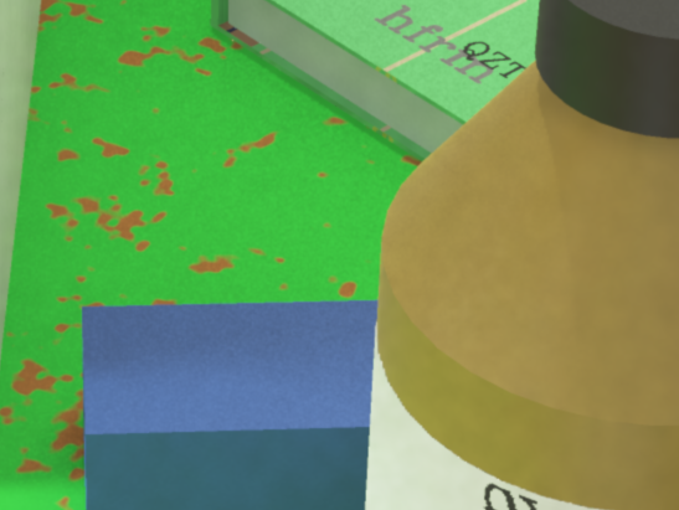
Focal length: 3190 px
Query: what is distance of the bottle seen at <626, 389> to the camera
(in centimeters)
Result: around 35.2 centimeters
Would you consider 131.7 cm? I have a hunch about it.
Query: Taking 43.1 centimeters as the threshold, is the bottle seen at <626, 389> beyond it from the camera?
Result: no
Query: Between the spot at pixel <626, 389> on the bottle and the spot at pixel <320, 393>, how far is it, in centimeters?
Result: around 11.7 centimeters
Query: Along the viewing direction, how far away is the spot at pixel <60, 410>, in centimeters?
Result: around 49.2 centimeters
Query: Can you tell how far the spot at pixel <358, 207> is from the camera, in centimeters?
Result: around 53.5 centimeters
